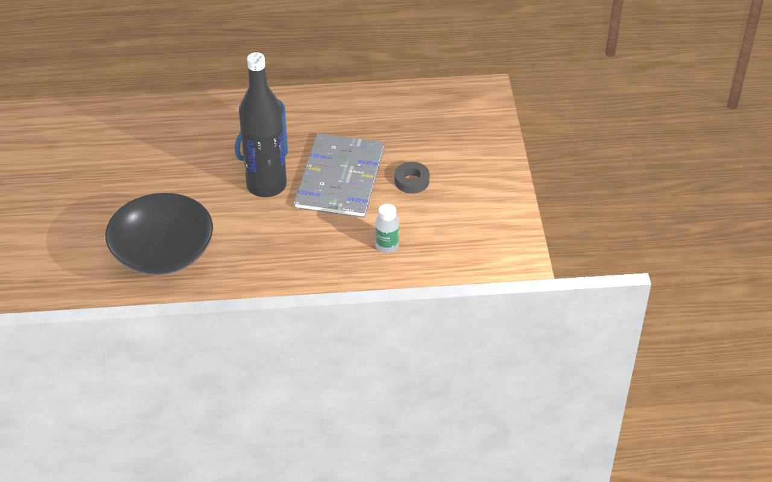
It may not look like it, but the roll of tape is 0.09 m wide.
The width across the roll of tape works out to 0.09 m.
